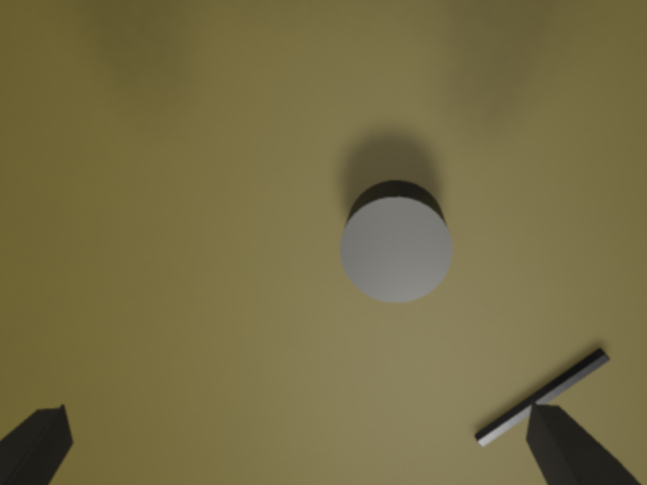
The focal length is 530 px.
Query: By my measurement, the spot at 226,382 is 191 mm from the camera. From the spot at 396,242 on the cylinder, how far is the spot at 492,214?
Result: Roughly 37 mm.
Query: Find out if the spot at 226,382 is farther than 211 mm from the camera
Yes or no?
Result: No.
